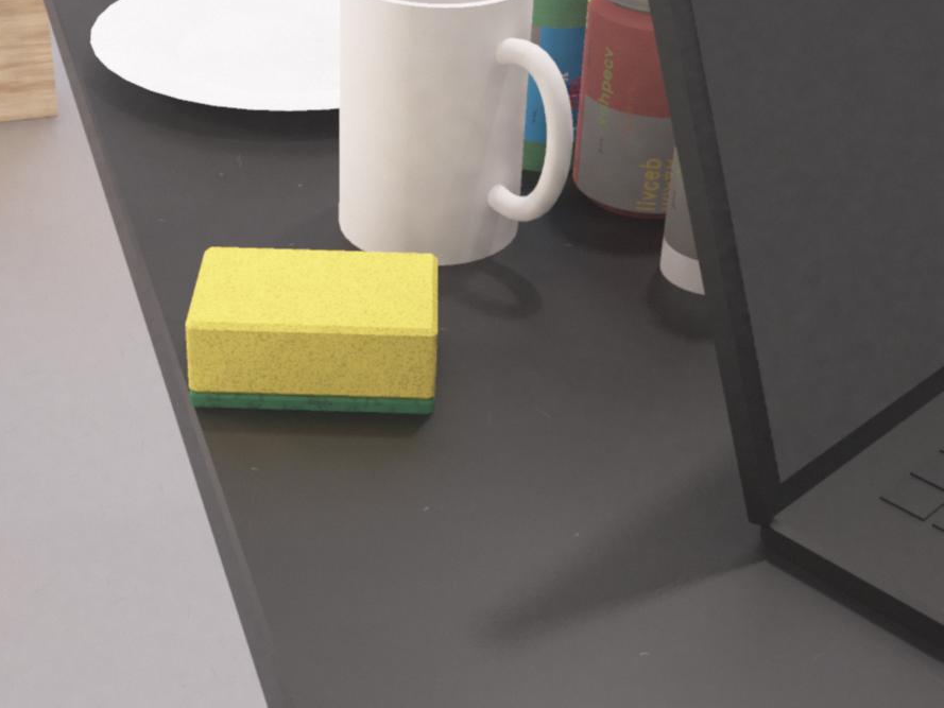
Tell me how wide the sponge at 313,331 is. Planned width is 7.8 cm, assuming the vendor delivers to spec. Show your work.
Distance from the camera ≈ 54.7 cm
Opposite edges: (186, 326), (436, 334)
Apparent size = √((436 − 186)² + (334 − 326)²) = 250 px
Focal length ≈ 1560 px
True size = distance from the camera × apparent size ÷ focal length = 54.7 × 250 ÷ 1560 = 8.8 cm
